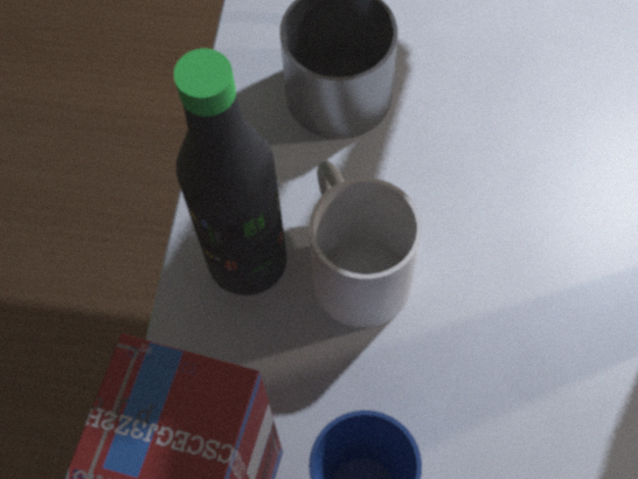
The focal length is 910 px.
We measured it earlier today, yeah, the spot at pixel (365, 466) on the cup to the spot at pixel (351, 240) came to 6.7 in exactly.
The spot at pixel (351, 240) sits 26.8 in from the camera.
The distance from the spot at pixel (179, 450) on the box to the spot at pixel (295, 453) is 7.8 in.
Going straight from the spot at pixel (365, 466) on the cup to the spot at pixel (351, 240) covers 6.7 in.
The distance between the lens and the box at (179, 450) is 16.9 in.
